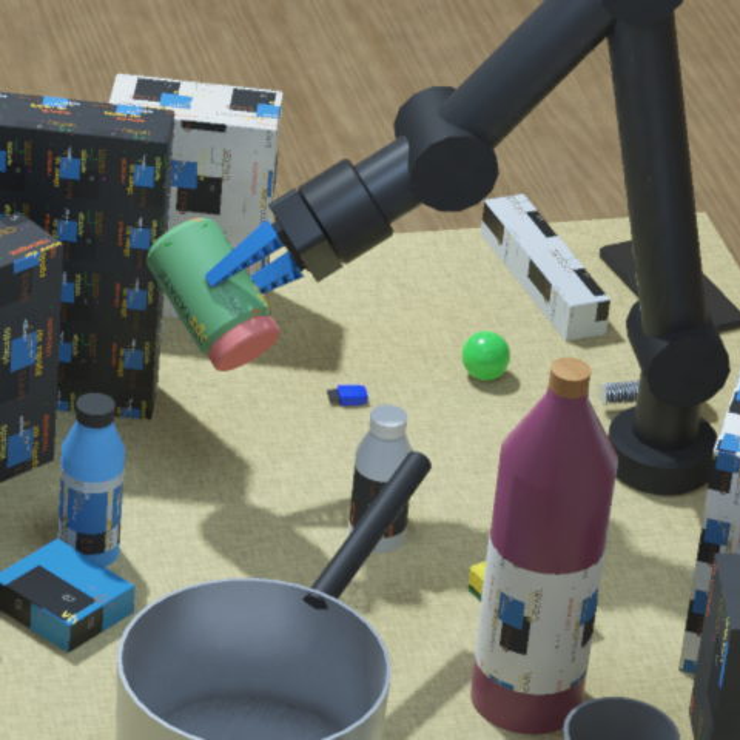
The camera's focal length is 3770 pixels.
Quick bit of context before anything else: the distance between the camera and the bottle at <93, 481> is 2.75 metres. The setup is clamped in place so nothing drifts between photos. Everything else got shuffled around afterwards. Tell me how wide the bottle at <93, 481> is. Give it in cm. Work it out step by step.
Distance ≈ 275.0 cm (from the question)
Endpoints: (61, 477), (123, 481)
Apparent span = √((123 - 61)² + (481 - 477)²) = 62 px
Physical span = distance · apparent span / focal length = 275.0 · 62 / 3770 = 4.5 cm
